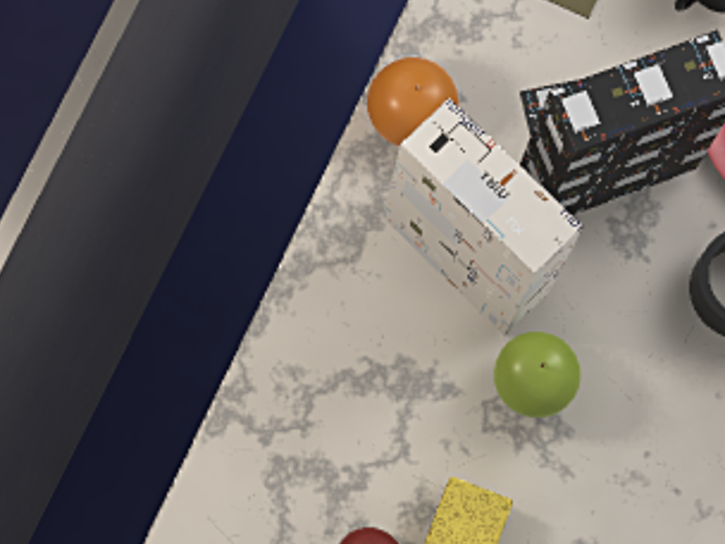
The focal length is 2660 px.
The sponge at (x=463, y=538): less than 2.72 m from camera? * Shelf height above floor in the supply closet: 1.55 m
yes

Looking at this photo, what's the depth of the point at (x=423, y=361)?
2.42 m

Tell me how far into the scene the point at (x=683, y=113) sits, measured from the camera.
2.25 m

